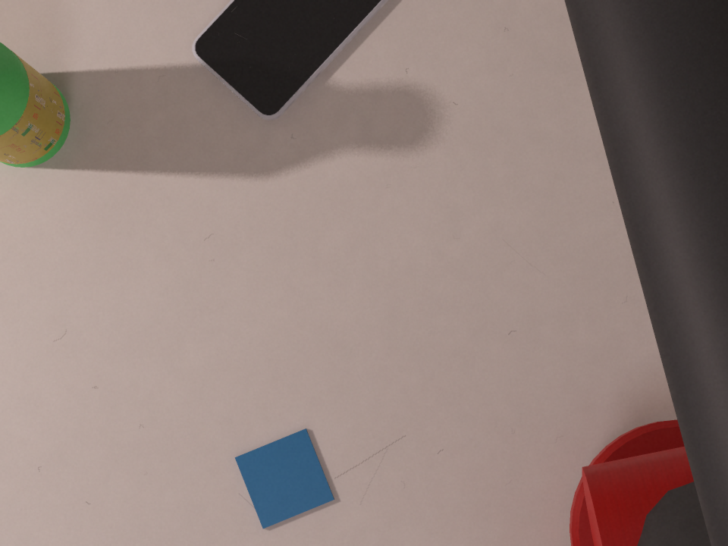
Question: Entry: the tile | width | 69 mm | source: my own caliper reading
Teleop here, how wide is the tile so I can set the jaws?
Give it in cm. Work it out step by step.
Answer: Physical span ≈ 6.9 cm (your figure)
Answer: 6.9 cm
